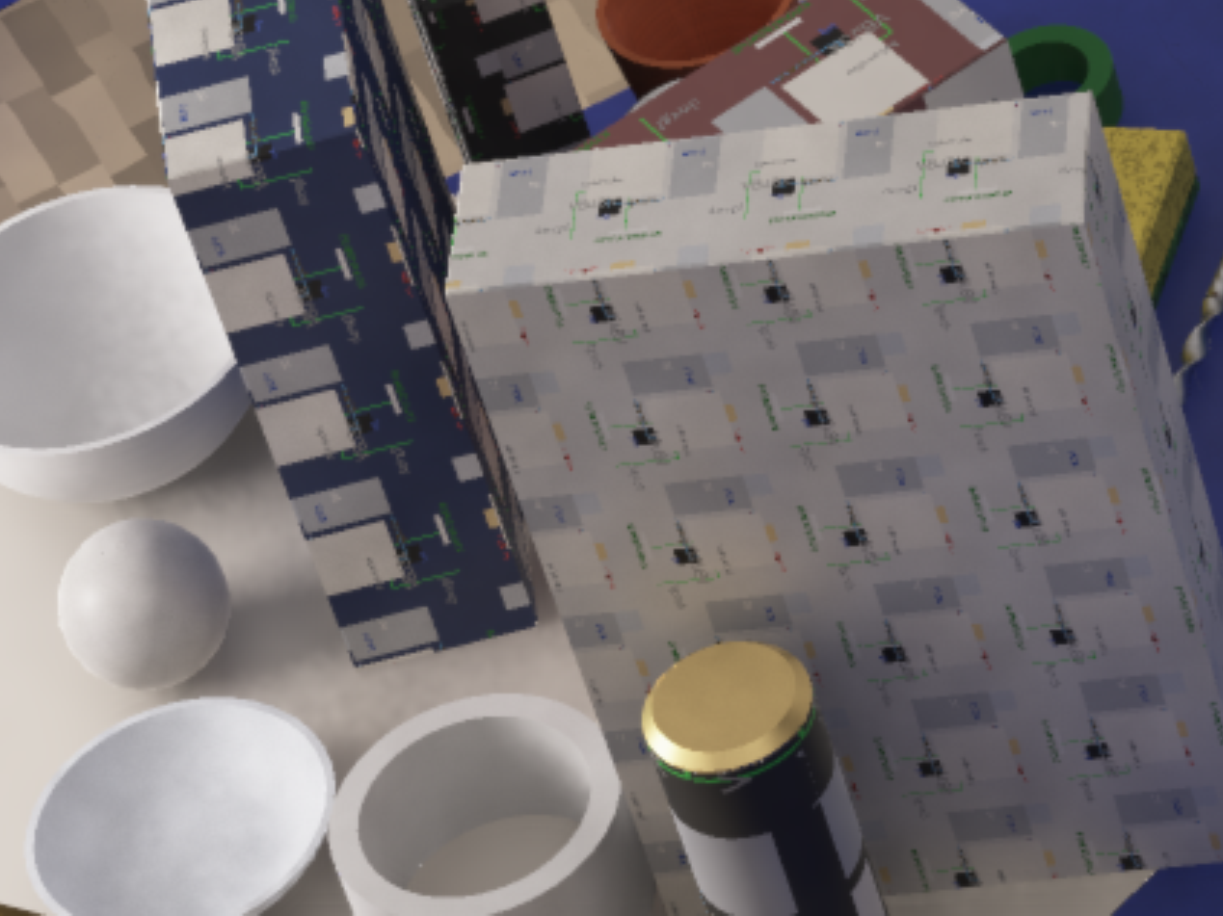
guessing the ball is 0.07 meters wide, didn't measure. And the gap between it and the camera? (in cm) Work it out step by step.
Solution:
Physical size ≈ 5.6 cm
Edges: (59, 603), (229, 603)
Size in pixels = 229 − 59 = 170 px
Focal length ≈ 8970 px
Distance = focal length × physical size ÷ size in pixels = 8970 × 5.6 ÷ 170 = 295.5 cm
